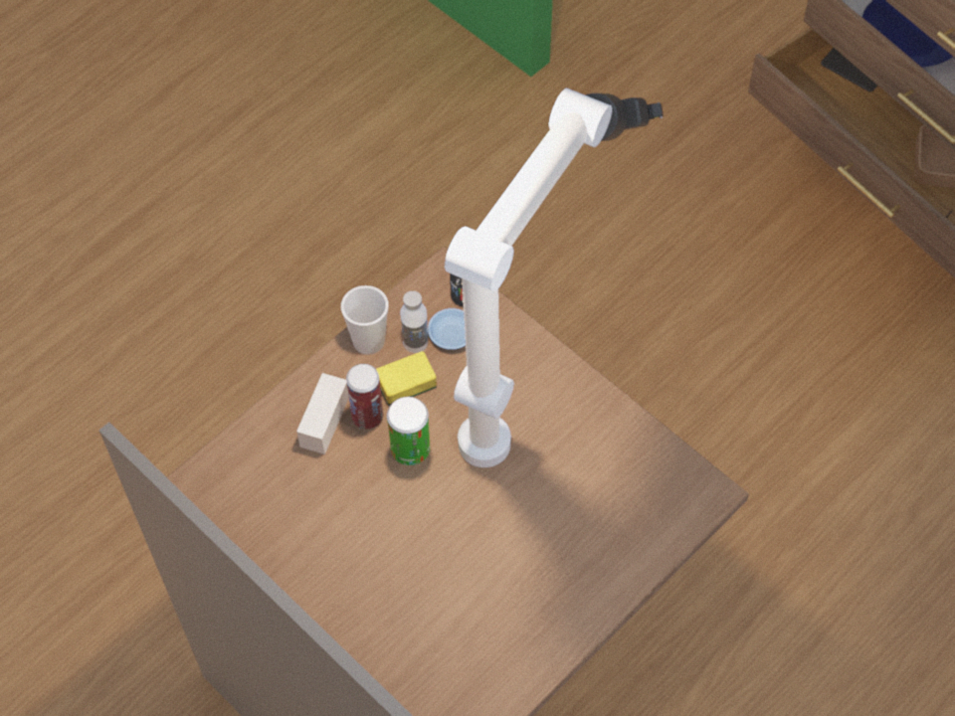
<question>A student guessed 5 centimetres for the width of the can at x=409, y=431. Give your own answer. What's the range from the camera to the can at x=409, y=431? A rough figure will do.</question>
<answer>about 266 centimetres</answer>
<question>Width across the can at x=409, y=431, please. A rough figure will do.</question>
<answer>about 6 centimetres</answer>
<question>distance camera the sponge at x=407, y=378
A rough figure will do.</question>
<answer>about 281 centimetres</answer>
